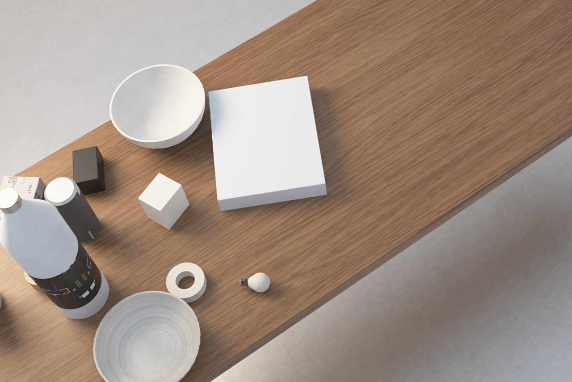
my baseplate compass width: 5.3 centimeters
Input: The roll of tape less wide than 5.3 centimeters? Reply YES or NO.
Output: NO
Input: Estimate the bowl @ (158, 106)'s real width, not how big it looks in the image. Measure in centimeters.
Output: roughly 16.8 centimeters
